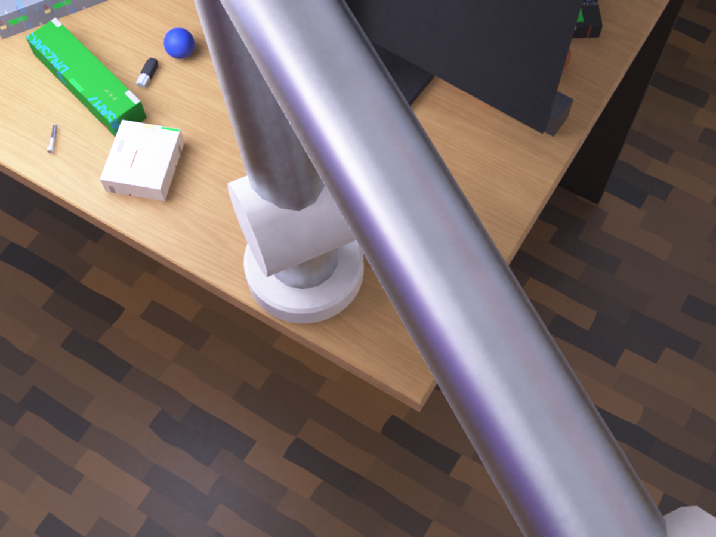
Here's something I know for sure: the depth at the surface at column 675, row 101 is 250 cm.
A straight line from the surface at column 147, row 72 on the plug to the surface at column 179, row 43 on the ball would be 6.8 cm long.
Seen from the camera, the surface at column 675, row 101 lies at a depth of 250 cm.
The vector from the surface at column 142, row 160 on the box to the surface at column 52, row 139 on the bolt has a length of 16.1 cm.
